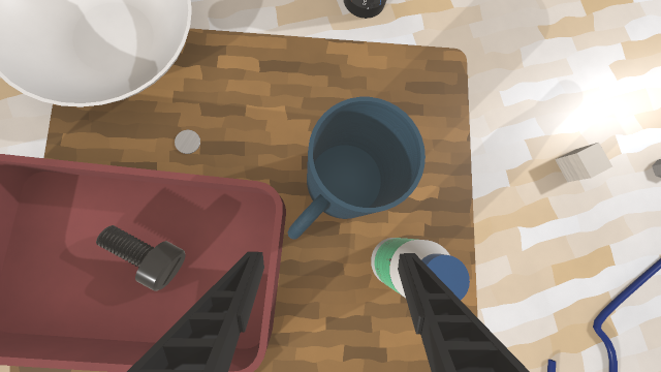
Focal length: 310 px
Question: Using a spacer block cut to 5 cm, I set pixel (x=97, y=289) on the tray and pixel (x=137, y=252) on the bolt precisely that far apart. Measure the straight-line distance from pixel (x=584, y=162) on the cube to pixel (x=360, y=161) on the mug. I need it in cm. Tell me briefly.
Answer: It comes to 18 cm.

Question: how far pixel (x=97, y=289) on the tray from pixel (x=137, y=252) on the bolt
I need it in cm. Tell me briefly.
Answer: 5 cm

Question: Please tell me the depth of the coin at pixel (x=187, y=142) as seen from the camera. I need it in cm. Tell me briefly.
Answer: It's 24 cm away.

